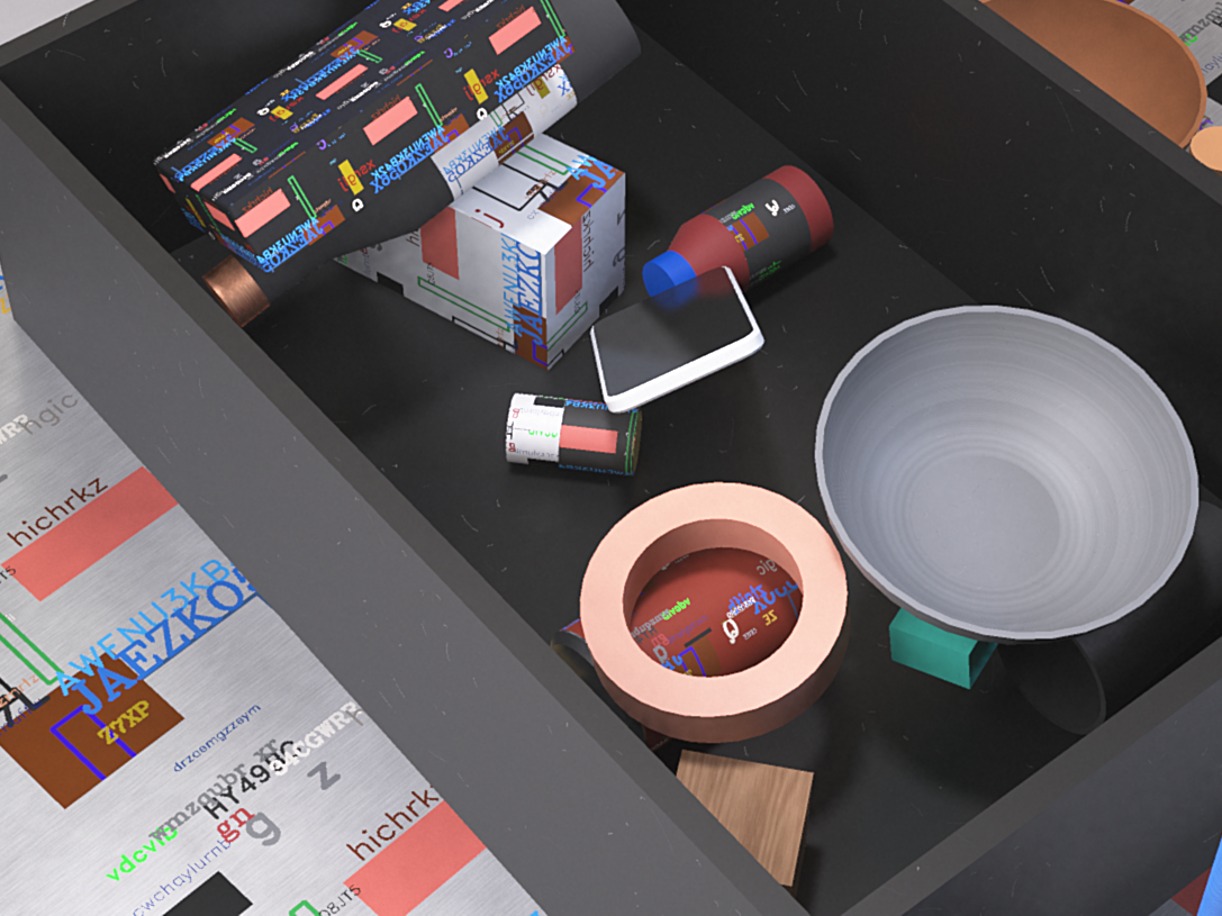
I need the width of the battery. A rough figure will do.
approx. 3 cm

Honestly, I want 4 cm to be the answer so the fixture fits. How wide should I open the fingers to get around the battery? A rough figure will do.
approx. 3 cm

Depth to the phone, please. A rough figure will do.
approx. 123 cm

